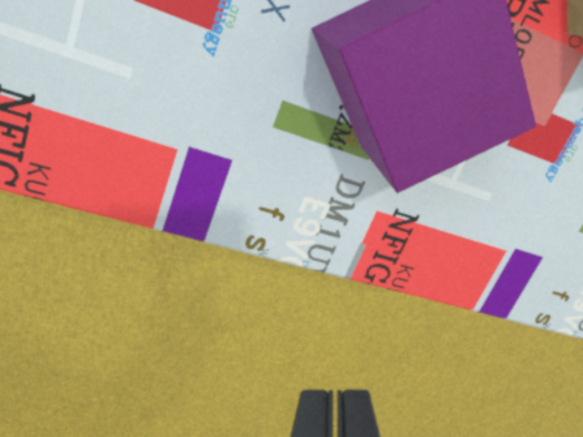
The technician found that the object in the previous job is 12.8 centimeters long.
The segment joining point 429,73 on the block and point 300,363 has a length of 118.5 centimeters.
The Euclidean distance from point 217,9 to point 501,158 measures 13.9 centimeters.
